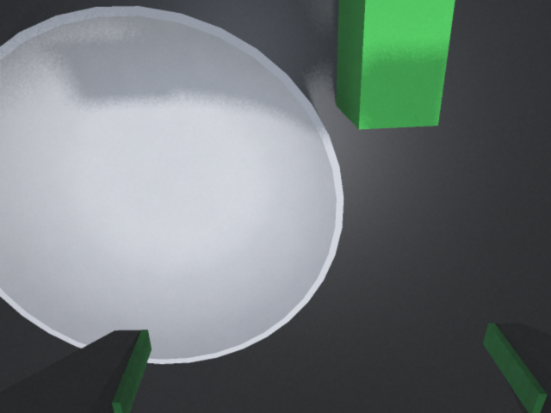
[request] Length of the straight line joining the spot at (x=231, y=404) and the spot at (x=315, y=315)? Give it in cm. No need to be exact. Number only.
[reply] 9
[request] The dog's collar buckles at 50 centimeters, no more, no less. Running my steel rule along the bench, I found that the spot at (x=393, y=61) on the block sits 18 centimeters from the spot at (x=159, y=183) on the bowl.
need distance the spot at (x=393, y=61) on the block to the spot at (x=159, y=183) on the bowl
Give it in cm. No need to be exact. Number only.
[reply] 18
